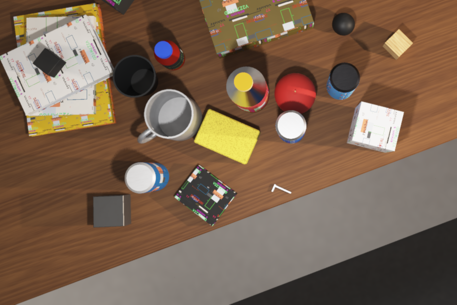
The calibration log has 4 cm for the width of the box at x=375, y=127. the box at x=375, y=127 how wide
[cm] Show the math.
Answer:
Physical span = 4.0 cm, as given
No estimate is needed, so the answer is 4.0 cm.
